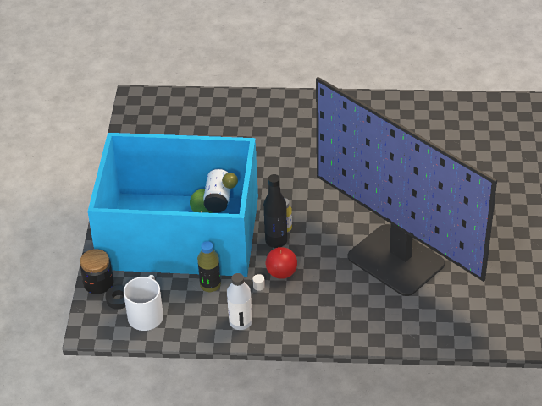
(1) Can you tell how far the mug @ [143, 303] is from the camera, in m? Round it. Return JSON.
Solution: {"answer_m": 3.4}
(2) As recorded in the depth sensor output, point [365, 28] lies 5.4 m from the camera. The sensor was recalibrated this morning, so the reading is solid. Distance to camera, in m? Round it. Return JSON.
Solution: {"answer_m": 5.4}
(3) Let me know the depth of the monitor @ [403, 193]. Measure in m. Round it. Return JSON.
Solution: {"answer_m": 3.5}
